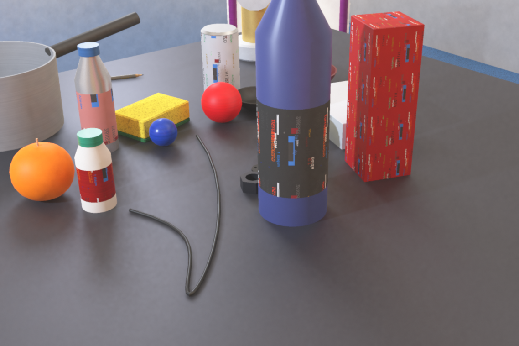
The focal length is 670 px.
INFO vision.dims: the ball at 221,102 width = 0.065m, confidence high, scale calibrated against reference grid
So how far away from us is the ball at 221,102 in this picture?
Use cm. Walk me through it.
Actual size = 6.5 cm (your figure)
Endpoints: (201, 102), (241, 102)
Size in pixels = 241 − 201 = 40 px
Depth = focal length × actual size ÷ size in pixels = 670 × 6.5 ÷ 40 = 108.9 cm
